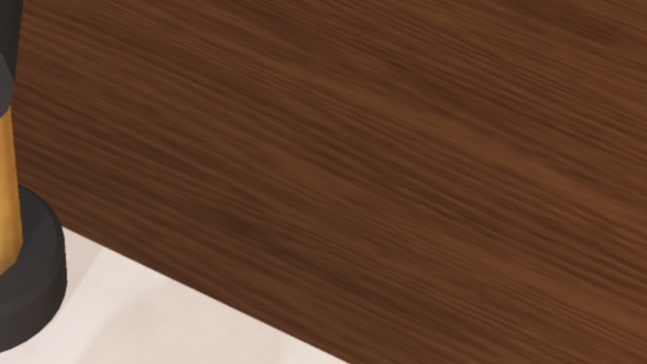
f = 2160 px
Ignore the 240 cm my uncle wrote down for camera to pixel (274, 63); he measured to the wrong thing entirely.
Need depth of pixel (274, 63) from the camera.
Somewhere near 243.5 cm.
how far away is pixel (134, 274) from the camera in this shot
The camera is 112.6 cm from pixel (134, 274).
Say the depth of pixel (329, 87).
That's 241.2 cm.
